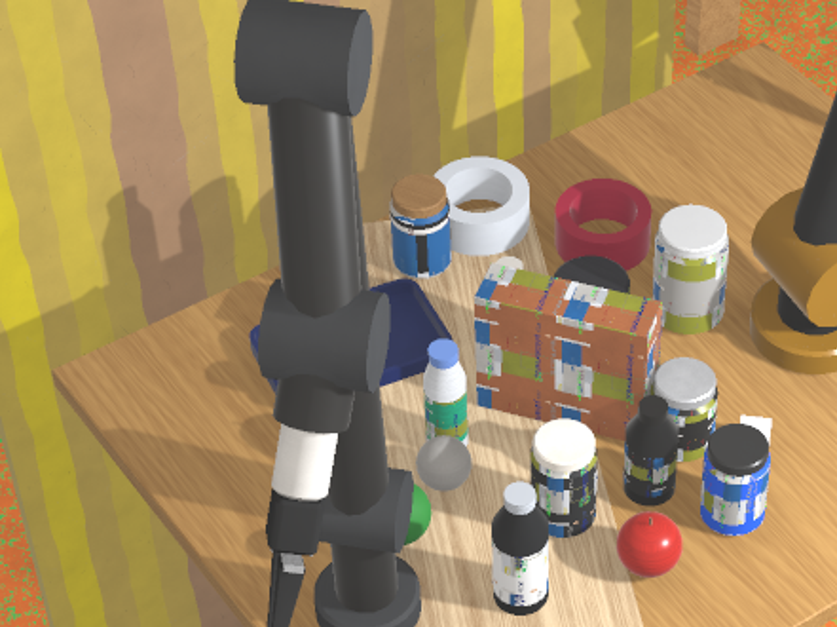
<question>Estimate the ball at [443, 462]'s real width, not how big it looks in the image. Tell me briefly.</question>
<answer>0.05 m or so.</answer>
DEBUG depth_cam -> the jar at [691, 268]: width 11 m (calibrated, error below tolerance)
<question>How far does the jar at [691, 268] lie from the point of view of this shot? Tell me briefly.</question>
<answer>2.49 m from the camera.</answer>
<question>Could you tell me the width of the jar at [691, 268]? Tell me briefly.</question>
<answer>I think there's been a mix-up: it looks like 0.07 m, not 11 m.</answer>
